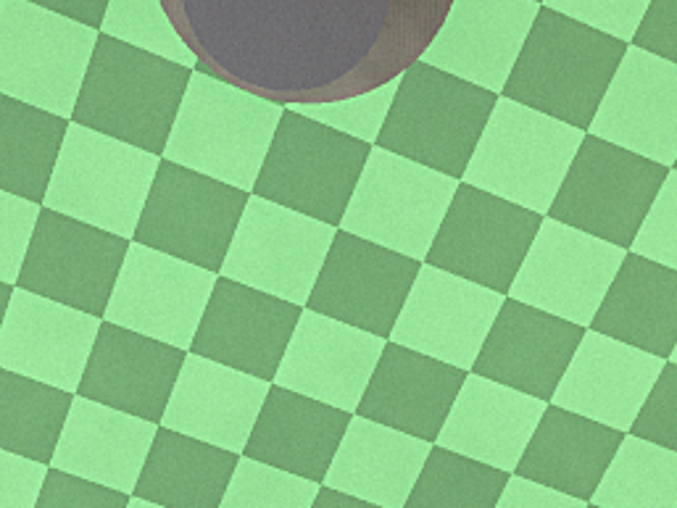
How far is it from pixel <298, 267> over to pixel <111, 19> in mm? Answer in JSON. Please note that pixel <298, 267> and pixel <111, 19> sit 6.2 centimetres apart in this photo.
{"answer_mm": 62}

